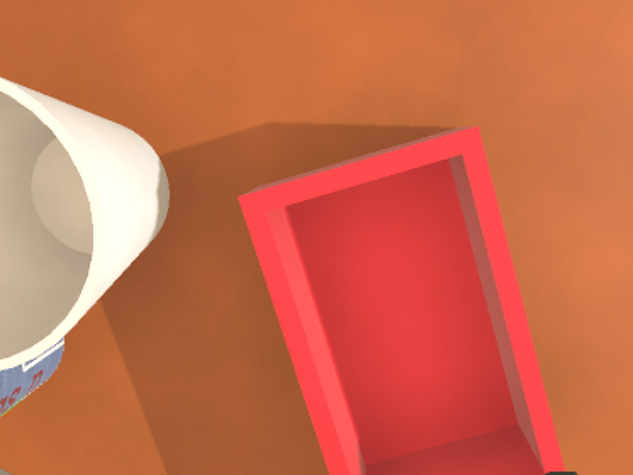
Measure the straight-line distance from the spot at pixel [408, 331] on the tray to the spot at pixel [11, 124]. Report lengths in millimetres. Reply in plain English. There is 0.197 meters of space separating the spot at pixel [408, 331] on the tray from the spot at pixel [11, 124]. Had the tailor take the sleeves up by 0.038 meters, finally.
That's given as 197 mm.
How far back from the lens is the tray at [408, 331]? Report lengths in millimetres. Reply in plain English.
It's 332 mm away.
